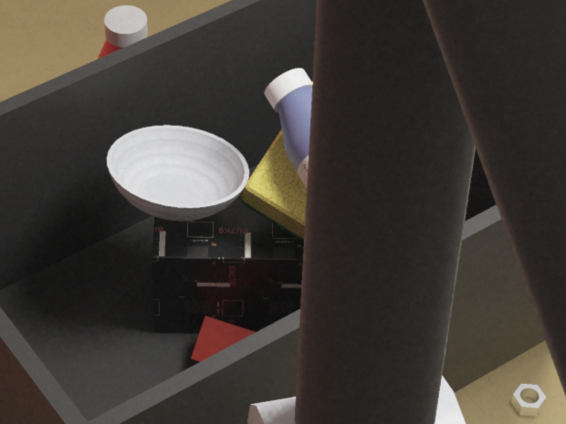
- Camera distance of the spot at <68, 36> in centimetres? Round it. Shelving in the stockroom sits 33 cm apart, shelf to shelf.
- about 144 cm
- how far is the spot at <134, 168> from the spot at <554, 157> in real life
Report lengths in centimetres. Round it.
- about 66 cm
